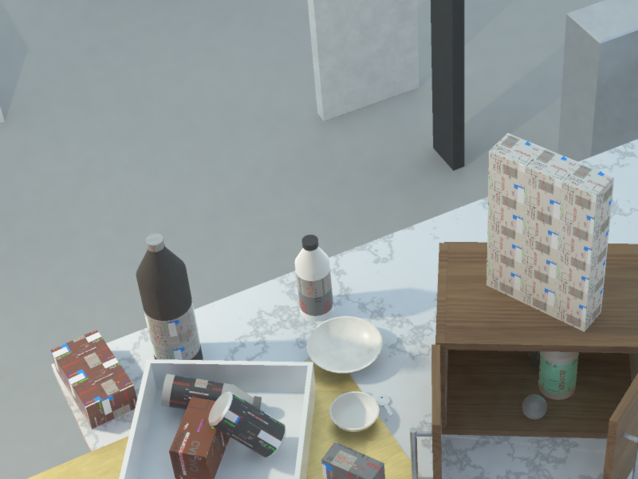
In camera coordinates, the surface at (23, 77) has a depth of 4.85 metres.
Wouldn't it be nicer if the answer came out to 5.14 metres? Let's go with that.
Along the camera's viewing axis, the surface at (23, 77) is 4.85 metres out.
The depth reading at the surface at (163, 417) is 2.49 metres.
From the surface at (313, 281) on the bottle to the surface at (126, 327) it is 1.48 metres.
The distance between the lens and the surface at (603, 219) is 2.12 metres.
